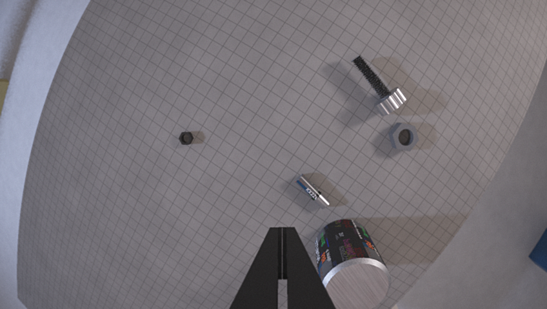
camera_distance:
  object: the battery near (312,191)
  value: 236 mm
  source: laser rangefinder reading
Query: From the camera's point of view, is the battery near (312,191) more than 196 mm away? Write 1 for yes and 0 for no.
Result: 1
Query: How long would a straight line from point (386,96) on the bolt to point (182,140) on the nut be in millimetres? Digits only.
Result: 185
